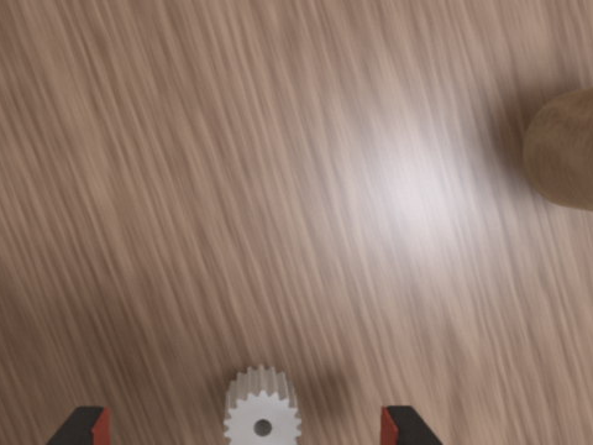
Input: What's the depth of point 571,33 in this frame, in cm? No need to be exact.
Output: ~18 centimeters
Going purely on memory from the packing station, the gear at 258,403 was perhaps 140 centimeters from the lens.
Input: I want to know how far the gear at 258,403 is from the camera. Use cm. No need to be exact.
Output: ~17 centimeters
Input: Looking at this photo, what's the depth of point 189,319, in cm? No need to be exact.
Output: ~19 centimeters
